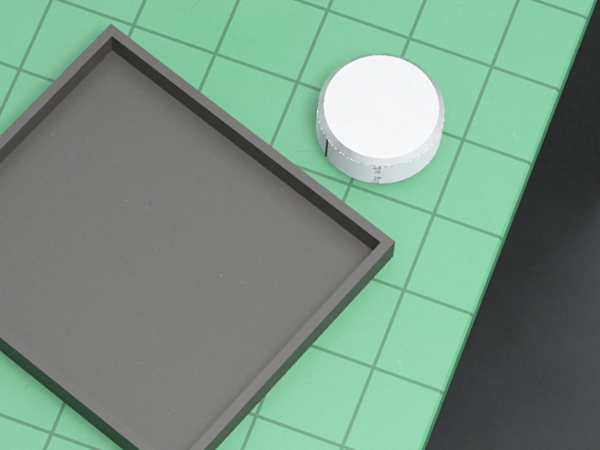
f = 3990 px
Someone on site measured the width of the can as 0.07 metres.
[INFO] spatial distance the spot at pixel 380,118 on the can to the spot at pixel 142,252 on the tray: 0.15 metres.
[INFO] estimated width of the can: 0.07 metres.
